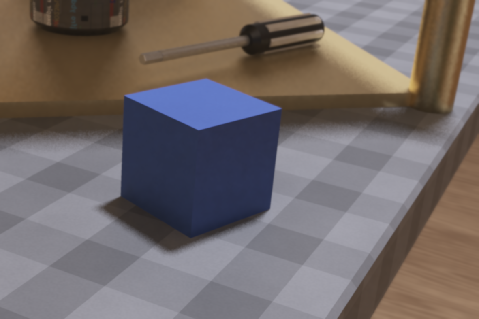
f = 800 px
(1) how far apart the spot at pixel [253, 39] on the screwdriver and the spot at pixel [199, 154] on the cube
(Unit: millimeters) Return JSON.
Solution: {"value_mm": 179}
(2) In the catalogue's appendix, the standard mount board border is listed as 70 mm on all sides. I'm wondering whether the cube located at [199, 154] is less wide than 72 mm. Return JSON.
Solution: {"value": true}
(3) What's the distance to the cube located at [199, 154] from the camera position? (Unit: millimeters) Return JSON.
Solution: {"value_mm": 229}
